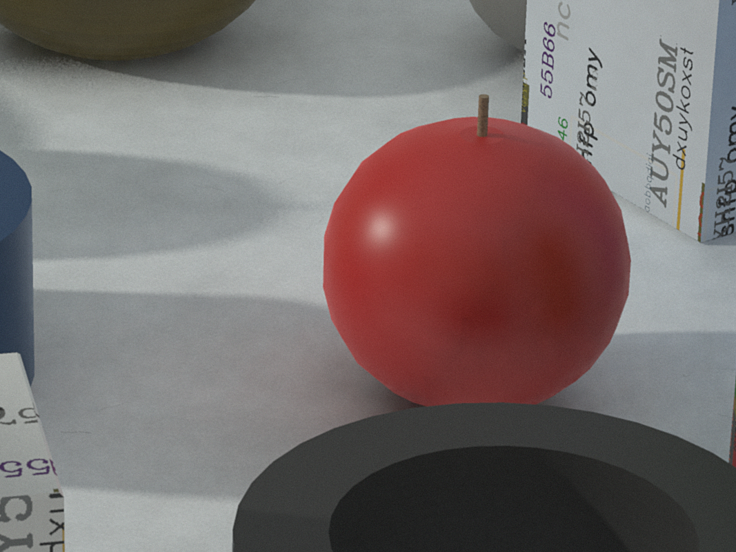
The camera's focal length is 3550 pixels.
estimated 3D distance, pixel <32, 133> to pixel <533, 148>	21.5cm
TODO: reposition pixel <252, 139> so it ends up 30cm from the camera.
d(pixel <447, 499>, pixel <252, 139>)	27.4cm
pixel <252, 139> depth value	101.9cm
